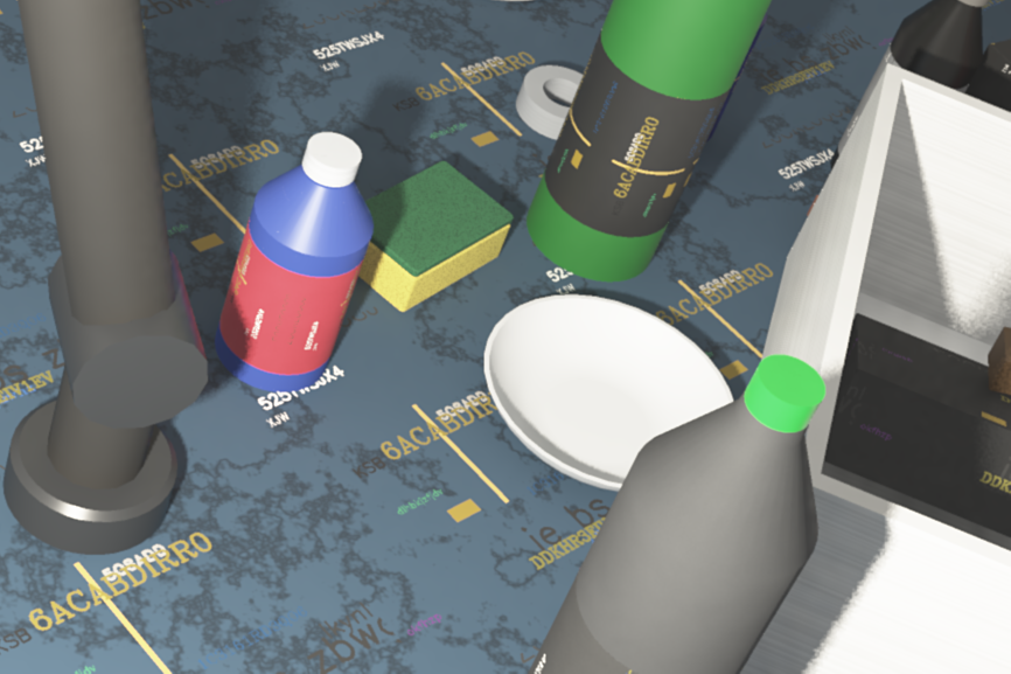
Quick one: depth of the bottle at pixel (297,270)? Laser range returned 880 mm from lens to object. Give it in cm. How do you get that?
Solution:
Depth = 88.0 cm, as given
So the depth is 88.0 cm.
